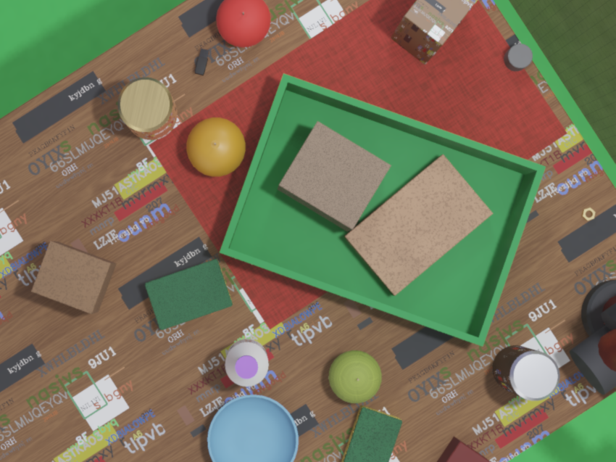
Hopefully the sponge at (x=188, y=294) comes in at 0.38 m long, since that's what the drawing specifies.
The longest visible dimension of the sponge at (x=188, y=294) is 0.11 m.
